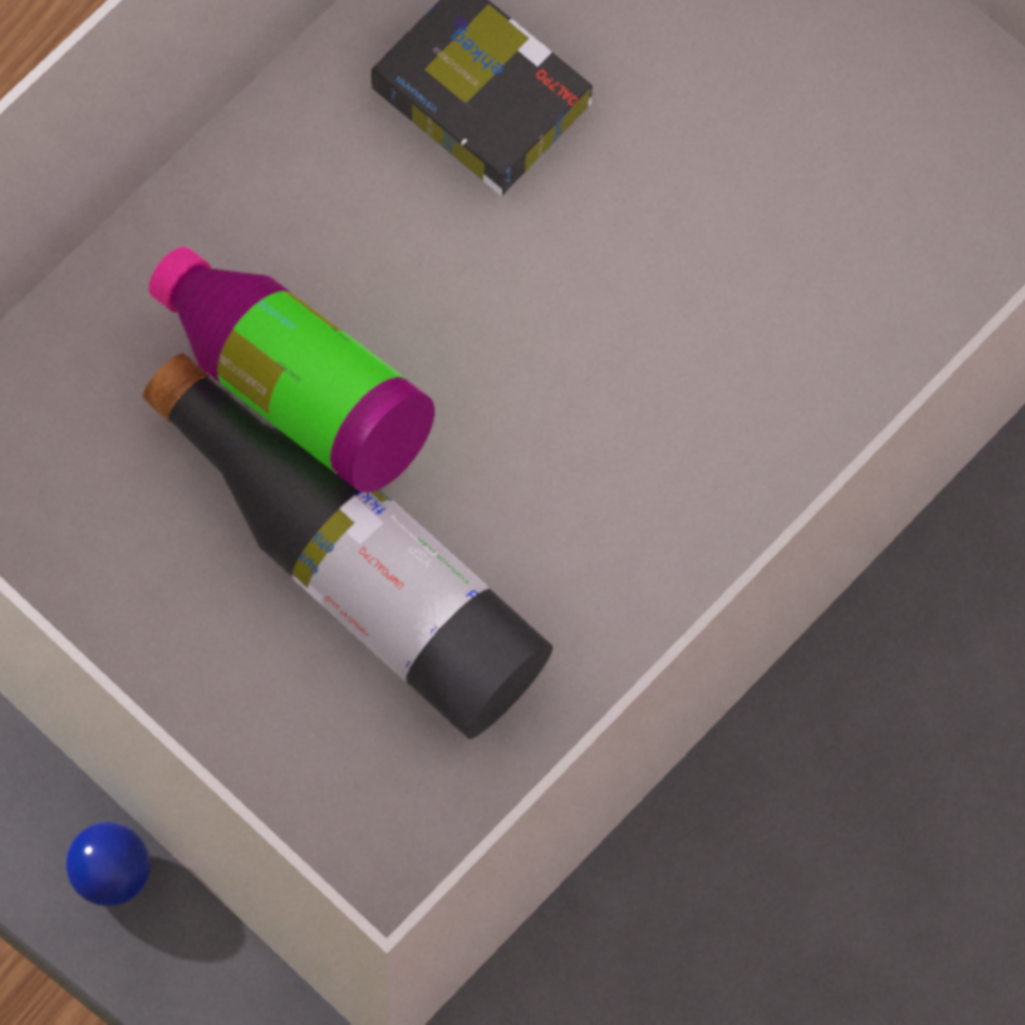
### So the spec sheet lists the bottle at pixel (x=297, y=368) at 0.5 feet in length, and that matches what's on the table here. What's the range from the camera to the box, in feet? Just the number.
7.4

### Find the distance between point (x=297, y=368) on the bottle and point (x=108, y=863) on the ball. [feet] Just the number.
0.8

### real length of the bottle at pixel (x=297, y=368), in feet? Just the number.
0.5

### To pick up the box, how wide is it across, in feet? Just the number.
0.3

